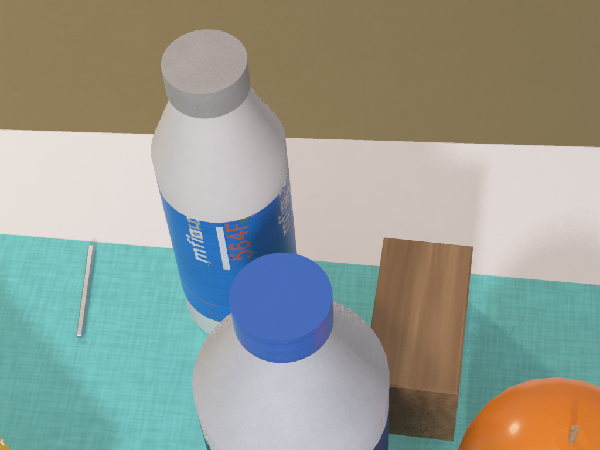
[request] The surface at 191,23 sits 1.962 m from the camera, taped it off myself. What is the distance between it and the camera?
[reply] 1.962 m
